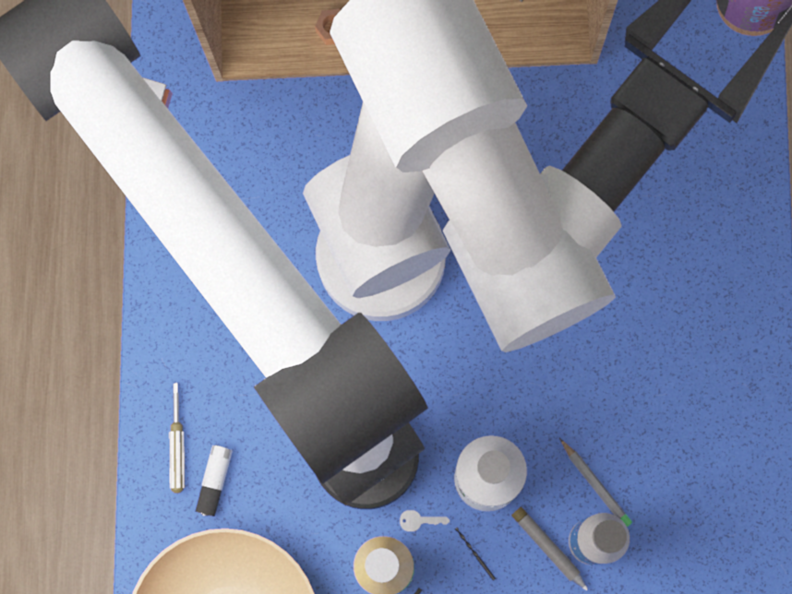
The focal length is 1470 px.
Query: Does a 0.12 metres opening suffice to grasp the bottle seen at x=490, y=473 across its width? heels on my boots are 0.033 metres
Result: Yes
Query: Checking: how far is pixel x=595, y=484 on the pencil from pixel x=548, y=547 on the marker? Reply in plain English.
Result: They're about 0.08 metres apart.
